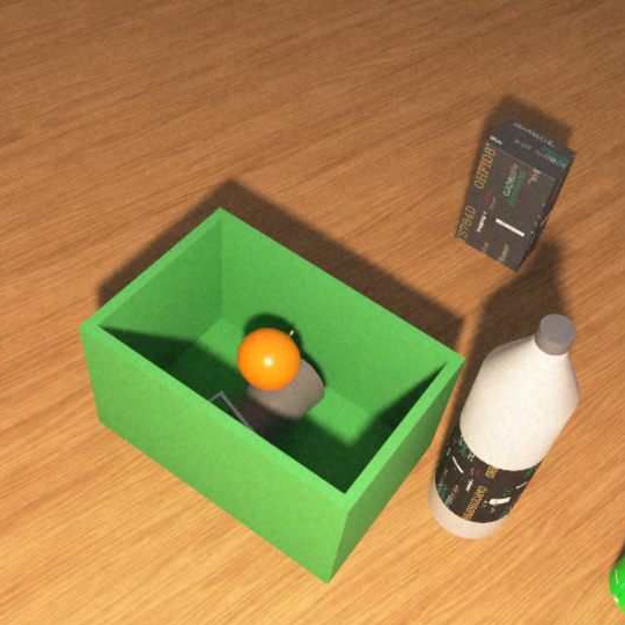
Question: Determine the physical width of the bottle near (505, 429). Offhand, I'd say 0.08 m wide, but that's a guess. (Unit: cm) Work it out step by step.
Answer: Distance: about 76.8 cm
Endpoints: (465, 403), (551, 446)
Span in the image = sqrt((551 - 465)^2 + (446 - 403)^2) = 96 px
Focal length: about 870 px
True span = distance * span in the image / focal length = 76.8 * 96 / 870 = 8.5 cm
